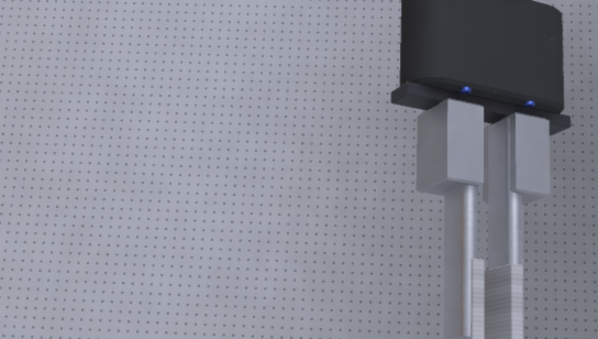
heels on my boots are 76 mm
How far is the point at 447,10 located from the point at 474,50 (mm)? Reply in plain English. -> Straight-line distance, the point at 447,10 to the point at 474,50: 21 mm.
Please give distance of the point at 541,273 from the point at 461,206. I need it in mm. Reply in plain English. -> Measured point to point, the point at 541,273 and the point at 461,206 are 736 mm apart.
